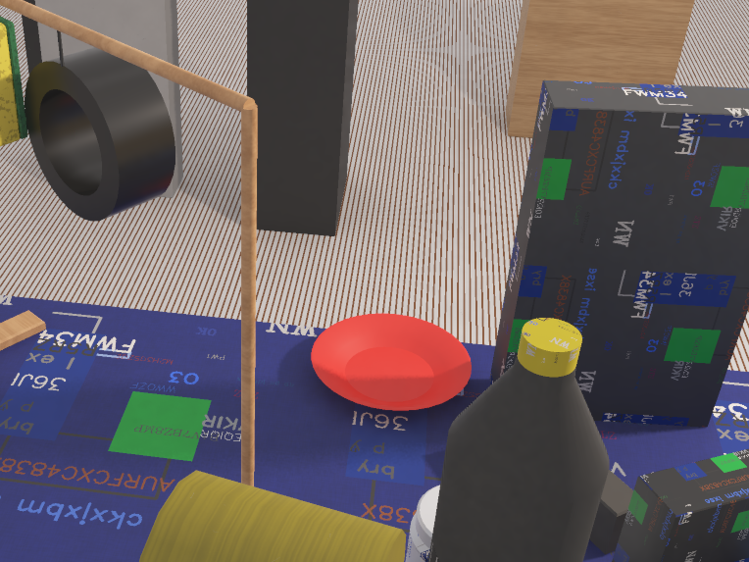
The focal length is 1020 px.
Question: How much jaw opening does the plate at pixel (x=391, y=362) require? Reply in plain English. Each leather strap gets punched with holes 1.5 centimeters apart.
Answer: The plate at pixel (x=391, y=362) measures 15.2 centimeters across.

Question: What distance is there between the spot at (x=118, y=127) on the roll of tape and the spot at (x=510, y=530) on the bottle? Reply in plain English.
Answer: Between the spot at (x=118, y=127) on the roll of tape and the spot at (x=510, y=530) on the bottle, the distance is 34.8 centimeters.

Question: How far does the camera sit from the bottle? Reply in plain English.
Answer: In camera coordinates, the bottle has a depth of 54.4 centimeters.

